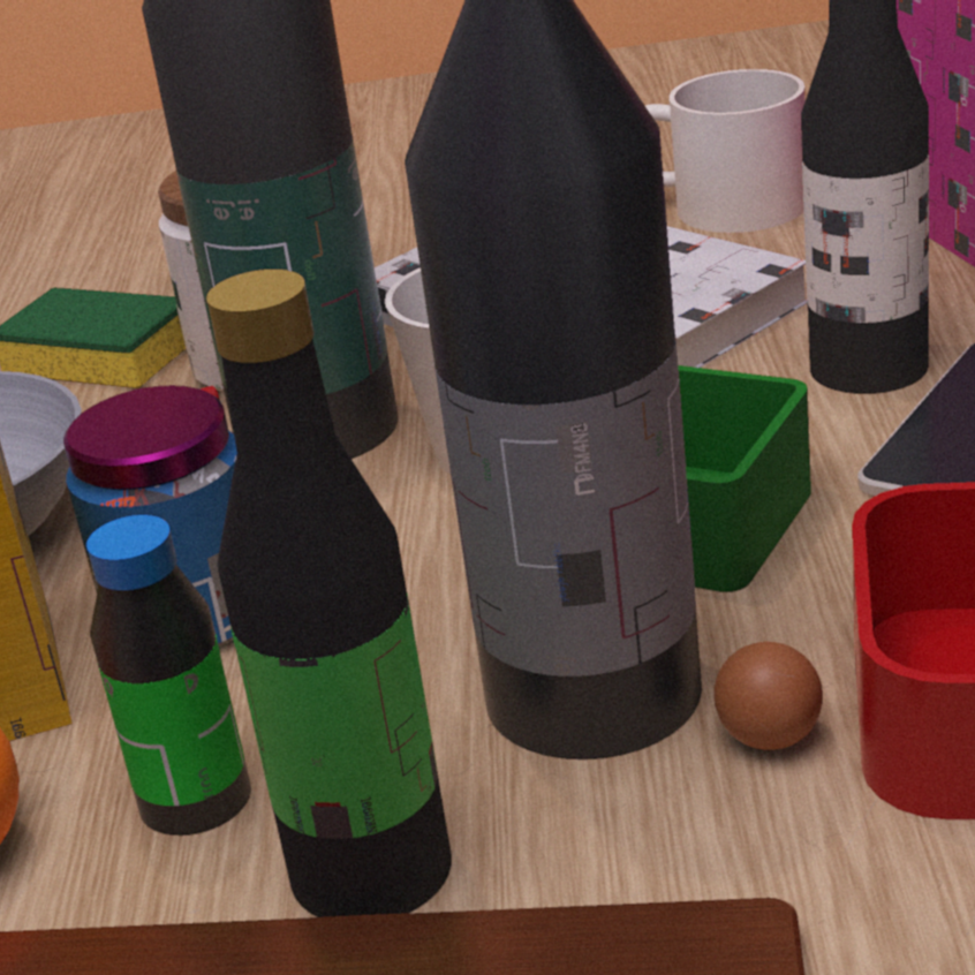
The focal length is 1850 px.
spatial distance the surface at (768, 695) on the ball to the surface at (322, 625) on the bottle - 19cm.
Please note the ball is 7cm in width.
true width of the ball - 7cm.
